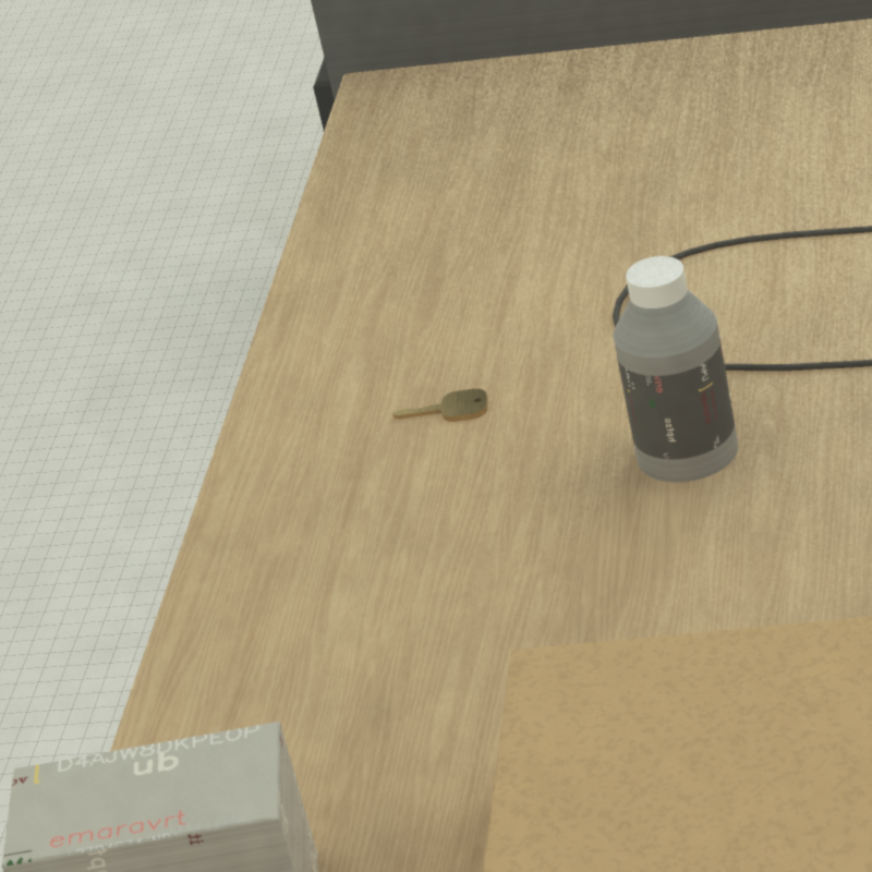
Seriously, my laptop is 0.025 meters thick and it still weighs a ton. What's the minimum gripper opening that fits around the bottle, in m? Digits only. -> 0.05
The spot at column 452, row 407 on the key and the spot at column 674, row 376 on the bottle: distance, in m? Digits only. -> 0.18
